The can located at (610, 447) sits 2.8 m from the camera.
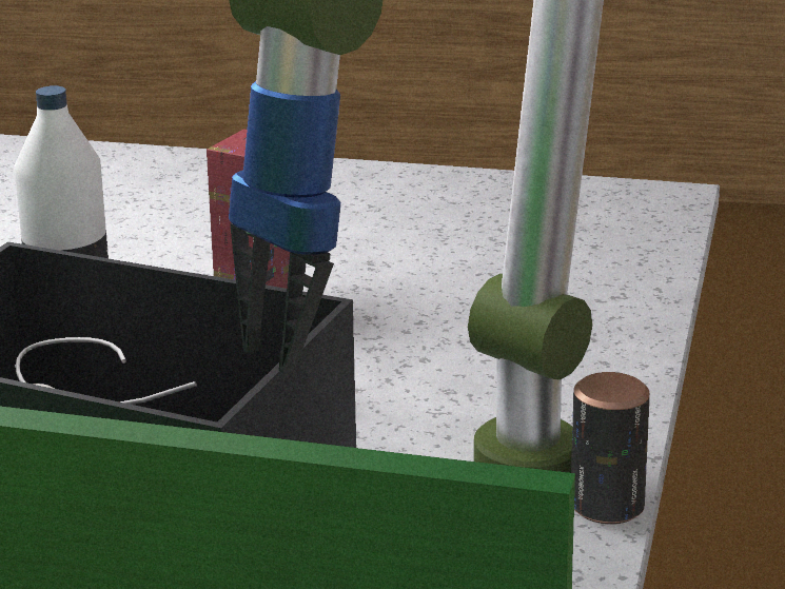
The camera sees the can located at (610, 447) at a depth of 2.8 m.
